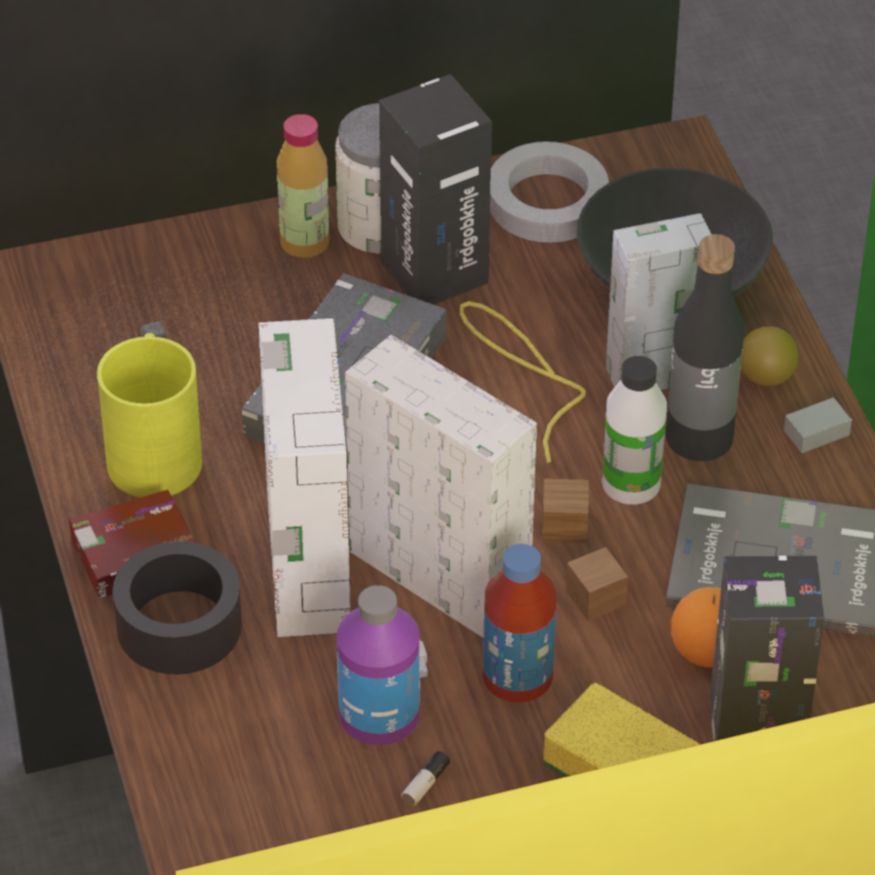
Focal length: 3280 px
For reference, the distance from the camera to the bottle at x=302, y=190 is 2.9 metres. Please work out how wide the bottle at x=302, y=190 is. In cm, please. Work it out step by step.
Depth ≈ 290.0 cm, as given
Opposite edges: (278, 186), (327, 185)
Size in the image = √((327 − 278)² + (186 − 185)²) = 49 px
True size = depth × size in the image ÷ focal length = 290.0 × 49 ÷ 3280 = 4.3 cm
